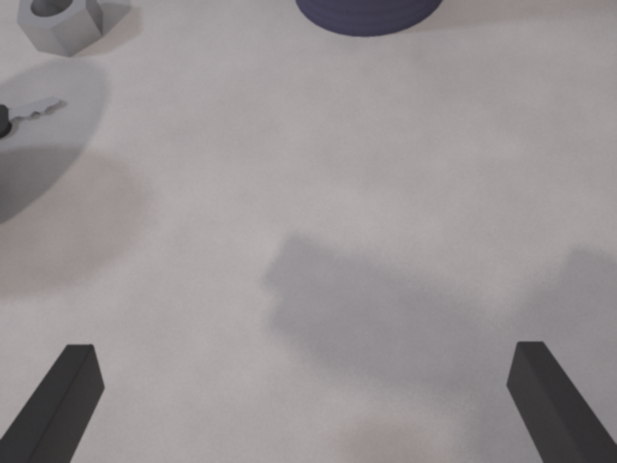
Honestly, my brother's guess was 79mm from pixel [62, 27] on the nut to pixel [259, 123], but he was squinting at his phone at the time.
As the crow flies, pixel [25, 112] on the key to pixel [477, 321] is 205mm.
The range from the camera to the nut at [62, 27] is 226mm.
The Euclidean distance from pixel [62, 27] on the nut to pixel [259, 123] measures 104mm.
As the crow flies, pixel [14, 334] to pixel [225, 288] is 75mm.
